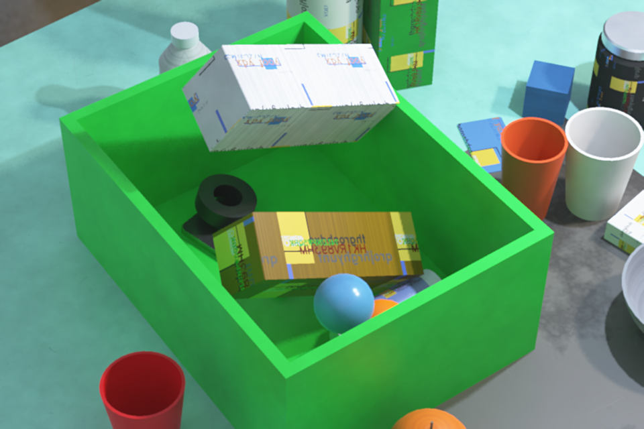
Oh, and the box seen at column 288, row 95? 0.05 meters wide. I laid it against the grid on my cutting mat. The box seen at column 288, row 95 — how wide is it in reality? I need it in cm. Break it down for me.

Real size ≈ 5.0 cm (your figure)
No estimate is needed, so the answer is 5.0 cm.
